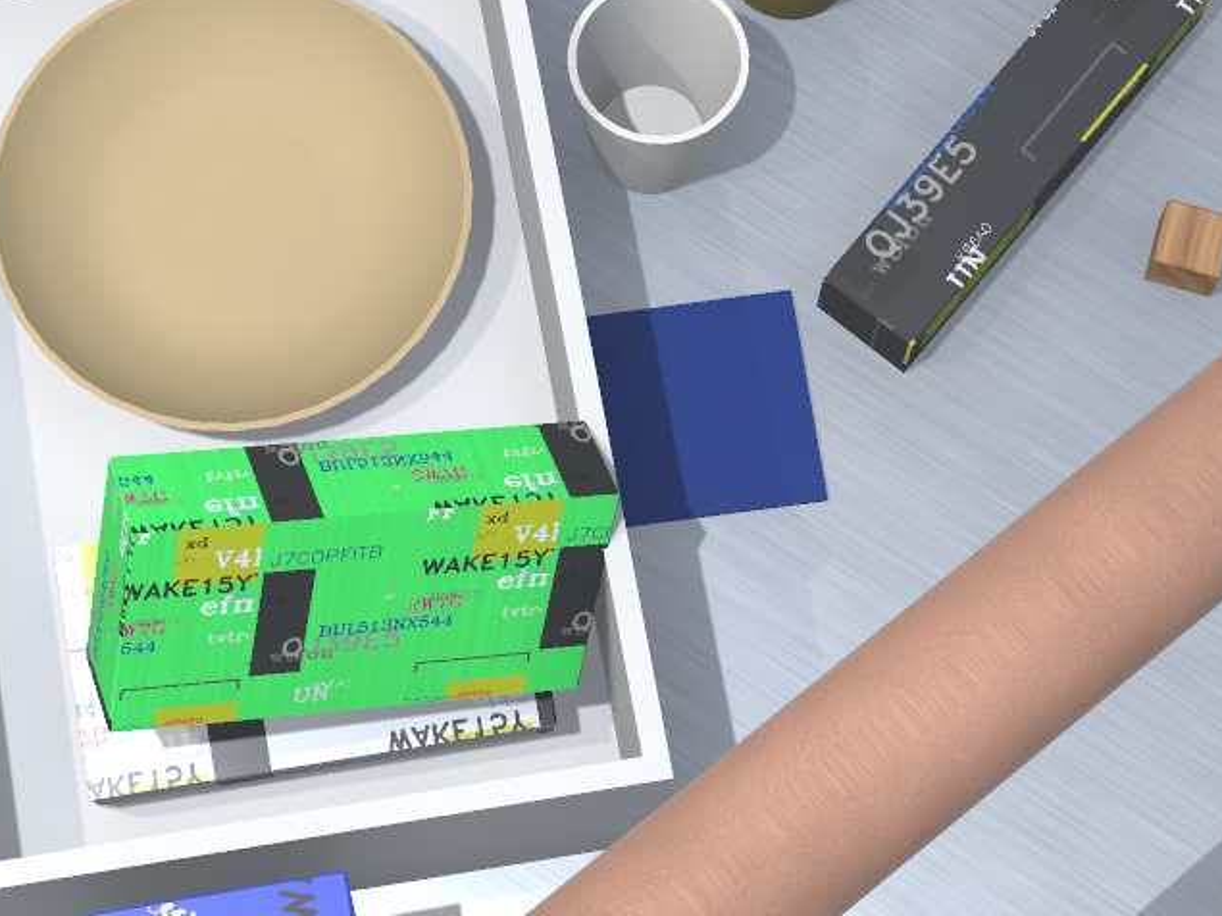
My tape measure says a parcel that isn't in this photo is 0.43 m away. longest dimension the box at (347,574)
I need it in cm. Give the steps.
Depth ~ 133.1 cm
Endpoints: (94, 596), (602, 557)
Size in the image = sqrt((602 - 94)**2 + (596 - 557)**2) = 509 px
Focal length ~ 3890 px
Actual size = depth * size in the image / focal length = 133.1 * 509 / 3890 = 17.4 cm
